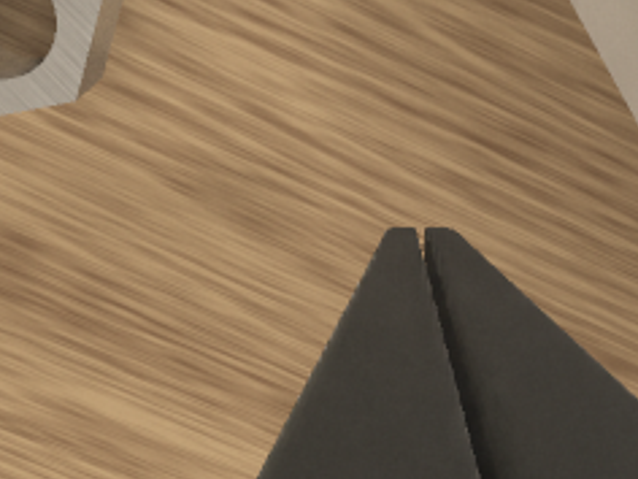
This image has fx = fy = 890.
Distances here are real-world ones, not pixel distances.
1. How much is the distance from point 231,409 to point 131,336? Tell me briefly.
2.6 cm
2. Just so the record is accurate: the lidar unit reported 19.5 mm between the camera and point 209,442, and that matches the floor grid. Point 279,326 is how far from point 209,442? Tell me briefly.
Somewhere around 3.2 cm.
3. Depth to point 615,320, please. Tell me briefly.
It's 18 cm away.
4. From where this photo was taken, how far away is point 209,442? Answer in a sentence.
It looks closer to 19.5 cm, so I'd double-check that 19.5 mm.
